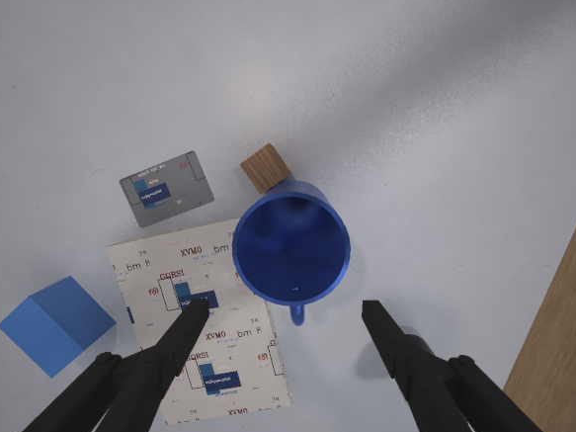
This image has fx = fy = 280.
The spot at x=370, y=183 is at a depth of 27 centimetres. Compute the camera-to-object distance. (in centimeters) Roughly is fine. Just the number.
27
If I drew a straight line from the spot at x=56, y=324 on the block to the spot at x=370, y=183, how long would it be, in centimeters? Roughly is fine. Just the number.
33
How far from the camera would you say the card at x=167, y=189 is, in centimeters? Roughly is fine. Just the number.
28
